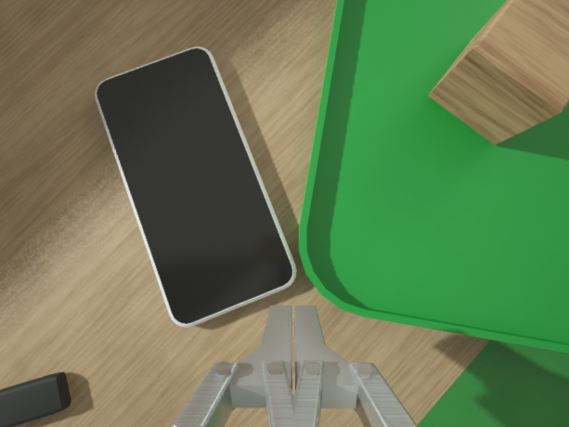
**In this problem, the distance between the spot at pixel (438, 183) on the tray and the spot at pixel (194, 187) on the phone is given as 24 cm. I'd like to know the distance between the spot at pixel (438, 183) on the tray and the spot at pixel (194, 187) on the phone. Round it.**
Straight line: 24 cm.

